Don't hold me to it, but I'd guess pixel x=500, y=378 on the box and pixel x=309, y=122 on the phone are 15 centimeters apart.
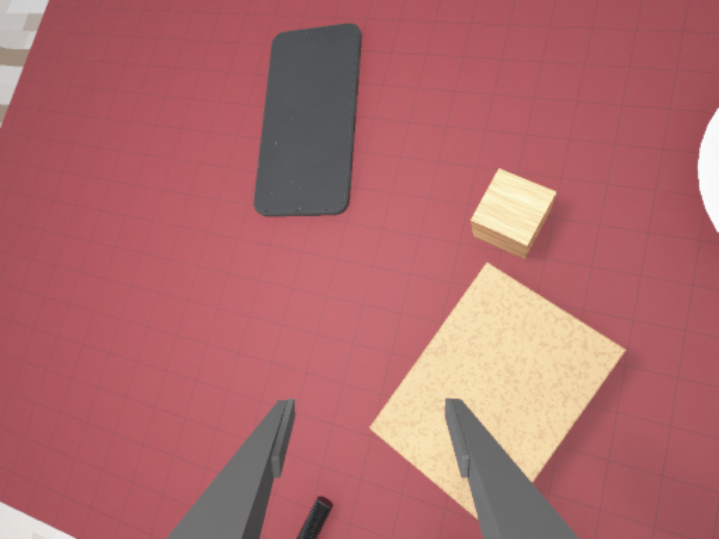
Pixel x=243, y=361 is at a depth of 35.6 centimeters.
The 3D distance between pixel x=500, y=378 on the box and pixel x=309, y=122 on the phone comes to 23.2 centimeters.
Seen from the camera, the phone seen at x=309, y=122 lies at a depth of 37.3 centimeters.
